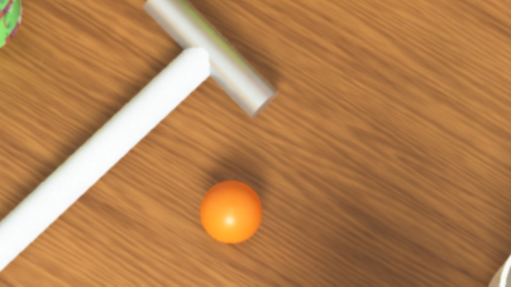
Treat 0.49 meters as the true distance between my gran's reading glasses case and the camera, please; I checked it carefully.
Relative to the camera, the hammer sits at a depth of 1.78 meters.
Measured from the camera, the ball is 1.75 meters away.
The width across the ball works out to 0.04 meters.
